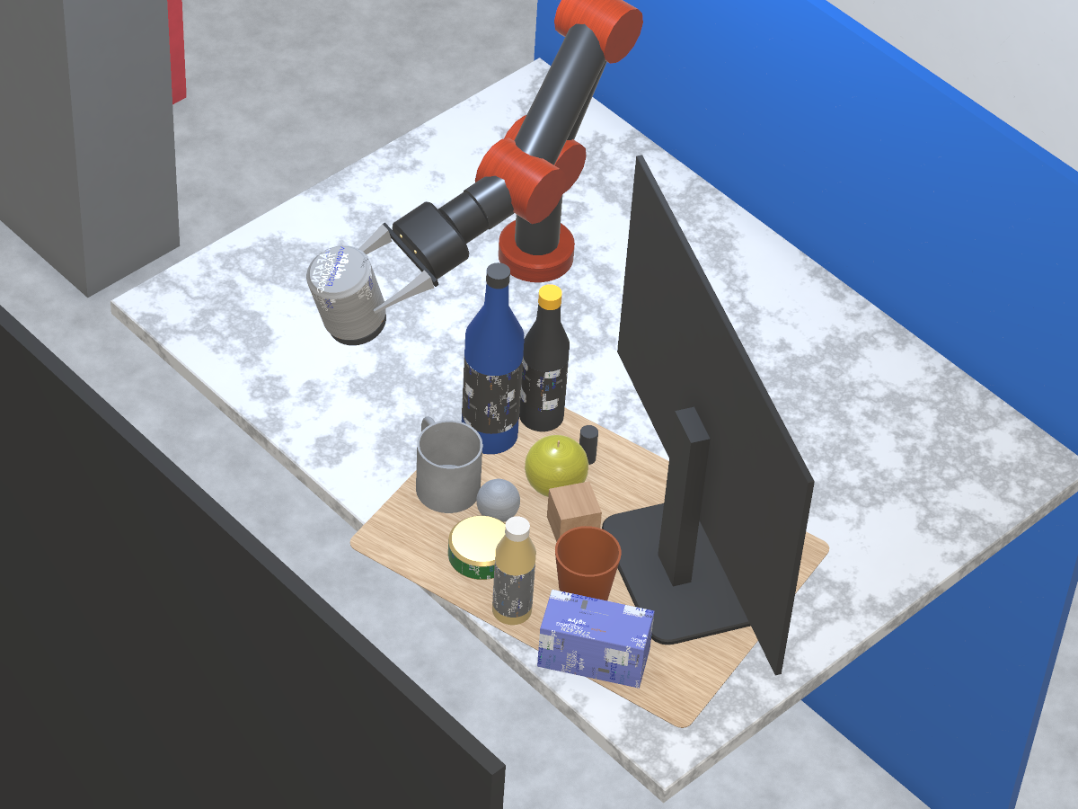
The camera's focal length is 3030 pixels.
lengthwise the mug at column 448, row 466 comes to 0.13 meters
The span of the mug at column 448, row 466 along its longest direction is 0.13 meters.
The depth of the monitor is 4 meters.
